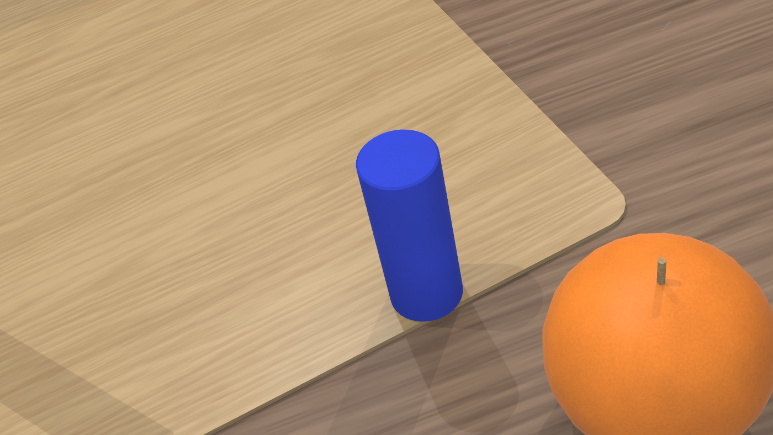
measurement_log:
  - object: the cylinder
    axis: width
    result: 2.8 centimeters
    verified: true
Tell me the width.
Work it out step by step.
Physical span = 2.8 cm (your figure)
No estimate is needed, so the answer is 2.8 cm.
